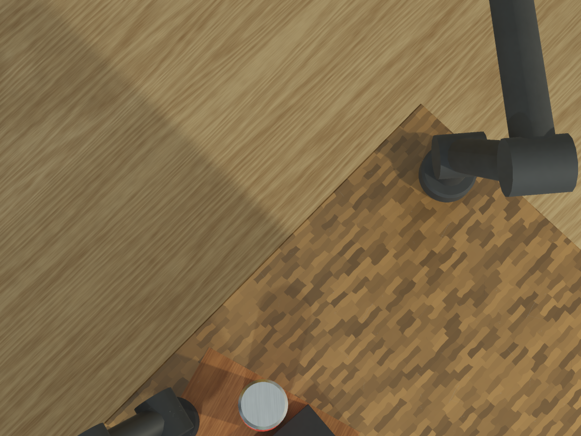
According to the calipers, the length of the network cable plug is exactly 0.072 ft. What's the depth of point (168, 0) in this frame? The camera sees point (168, 0) at a depth of 8.3 ft.
